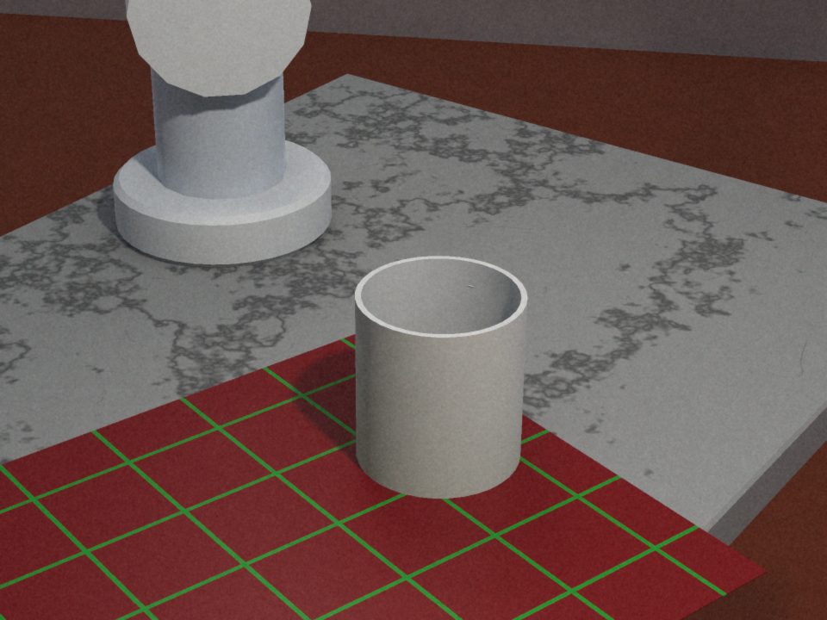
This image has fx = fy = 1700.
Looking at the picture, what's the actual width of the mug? 8.3 cm, roughly.
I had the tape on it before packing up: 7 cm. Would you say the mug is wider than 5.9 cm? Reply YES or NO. YES
